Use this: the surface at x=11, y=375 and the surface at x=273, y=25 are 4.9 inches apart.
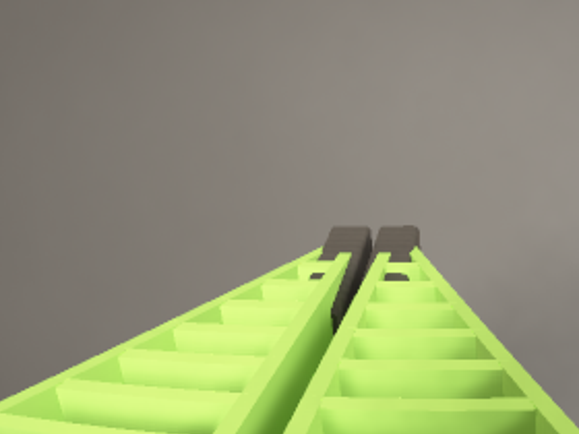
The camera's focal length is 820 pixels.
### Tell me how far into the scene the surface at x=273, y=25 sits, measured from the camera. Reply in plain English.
The camera is 8.2 inches from the surface at x=273, y=25.

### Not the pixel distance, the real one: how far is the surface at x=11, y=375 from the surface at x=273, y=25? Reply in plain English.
From what you told me, 4.9 inches.

